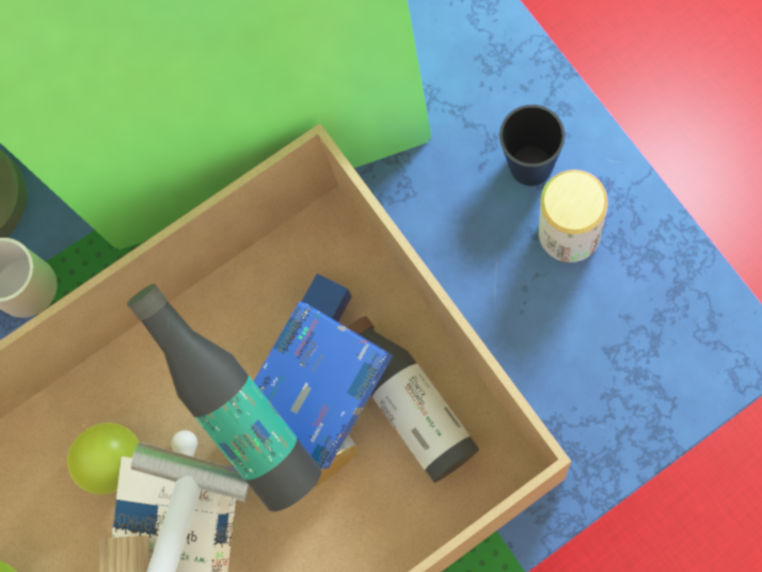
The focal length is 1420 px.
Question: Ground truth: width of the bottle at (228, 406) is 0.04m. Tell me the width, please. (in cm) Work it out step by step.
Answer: Real size ≈ 4.0 cm, as given
There's nothing to calculate: the width is 4.0 cm.
